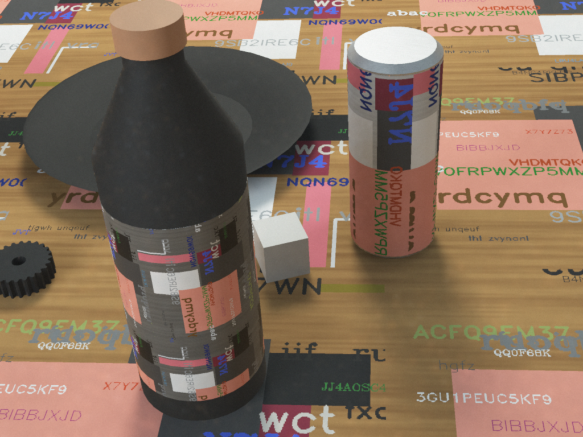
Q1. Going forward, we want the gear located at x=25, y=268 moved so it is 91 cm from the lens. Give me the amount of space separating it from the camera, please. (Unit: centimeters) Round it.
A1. 56

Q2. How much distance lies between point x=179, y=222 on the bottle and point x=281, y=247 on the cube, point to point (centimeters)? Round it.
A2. 15

